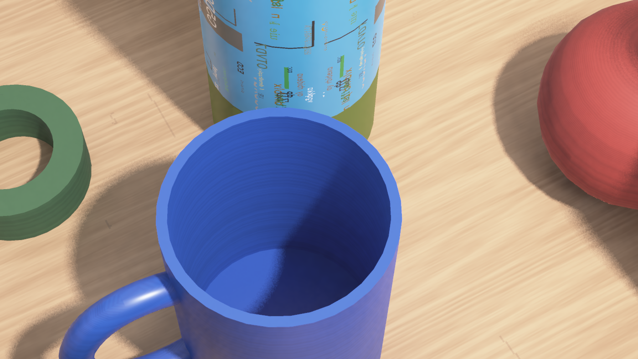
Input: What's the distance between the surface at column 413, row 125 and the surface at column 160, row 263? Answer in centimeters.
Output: I'd say 10.6 cm.
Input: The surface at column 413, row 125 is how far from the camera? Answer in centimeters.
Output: Roughly 45.1 cm.
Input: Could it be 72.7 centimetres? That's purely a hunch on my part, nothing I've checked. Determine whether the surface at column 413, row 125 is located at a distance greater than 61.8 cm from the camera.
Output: No
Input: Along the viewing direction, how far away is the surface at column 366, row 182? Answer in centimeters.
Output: About 35.3 cm from the camera.
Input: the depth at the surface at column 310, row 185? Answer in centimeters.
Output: It's about 37.9 cm away.
